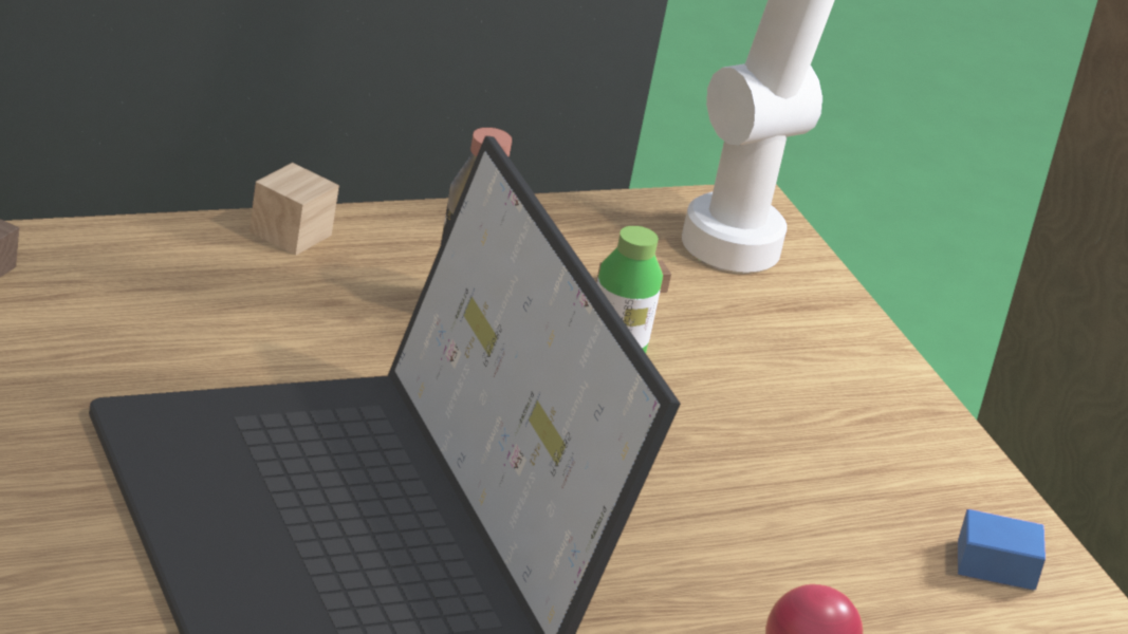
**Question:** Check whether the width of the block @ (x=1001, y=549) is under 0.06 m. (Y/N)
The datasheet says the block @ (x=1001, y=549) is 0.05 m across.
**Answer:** Y

